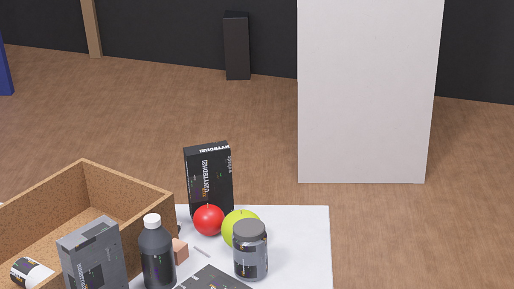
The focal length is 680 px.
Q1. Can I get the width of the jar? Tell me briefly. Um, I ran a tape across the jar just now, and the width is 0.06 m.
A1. 0.06 m wide.

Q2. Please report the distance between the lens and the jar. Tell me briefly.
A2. Depth: 1.17 m.

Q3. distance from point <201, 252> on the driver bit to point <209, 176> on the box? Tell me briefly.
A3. Straight line: 0.15 m.

